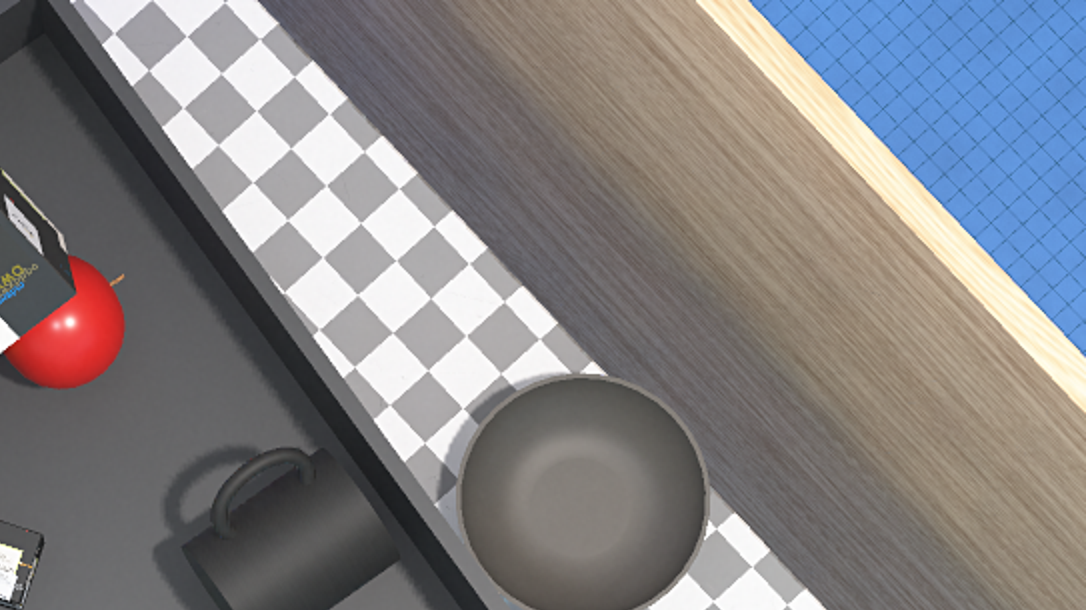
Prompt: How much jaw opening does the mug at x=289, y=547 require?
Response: My estimate is 11 cm.

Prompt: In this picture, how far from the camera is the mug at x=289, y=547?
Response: I'd estimate 368 cm.

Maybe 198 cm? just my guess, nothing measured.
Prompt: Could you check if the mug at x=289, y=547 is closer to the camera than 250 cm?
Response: no

